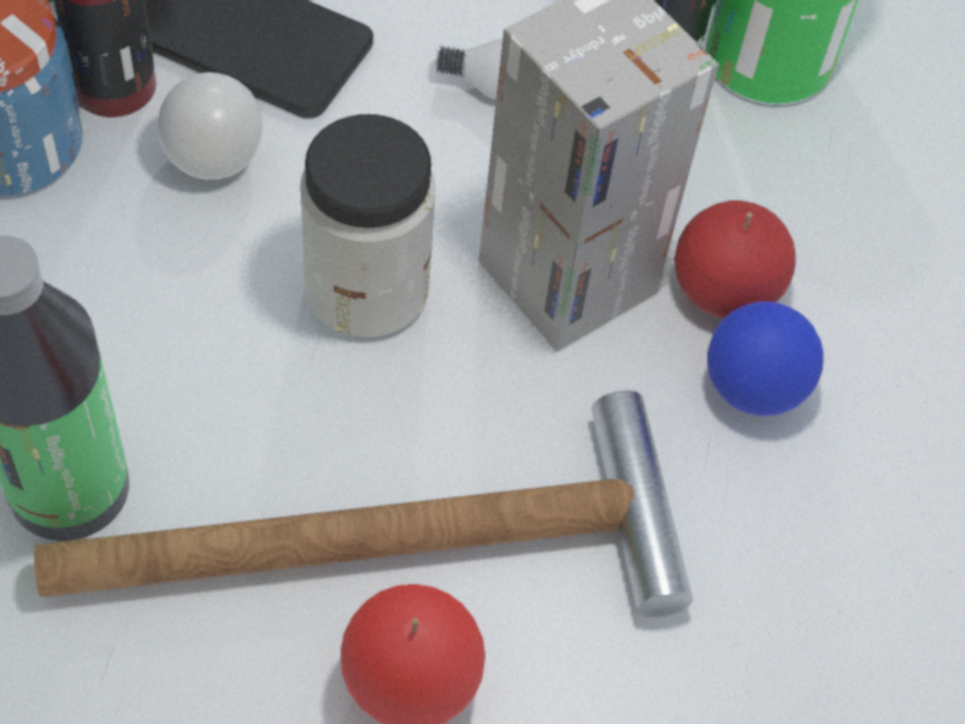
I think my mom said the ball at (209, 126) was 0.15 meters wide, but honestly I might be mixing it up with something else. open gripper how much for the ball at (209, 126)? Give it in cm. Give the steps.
Distance from the camera: about 90.9 cm
Edges: (158, 126), (261, 126)
Apparent span = 261 - 158 = 103 px
Focal length: about 1710 px
Real span = distance from the camera * apparent span / focal length = 90.9 * 103 / 1710 = 5.5 cm
